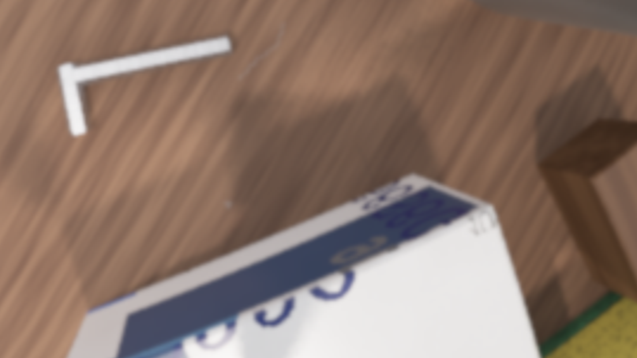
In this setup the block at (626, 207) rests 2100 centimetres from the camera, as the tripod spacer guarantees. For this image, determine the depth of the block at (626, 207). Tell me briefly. It looks closer to 15.5 centimetres, so I'd double-check that 2100 centimetres.
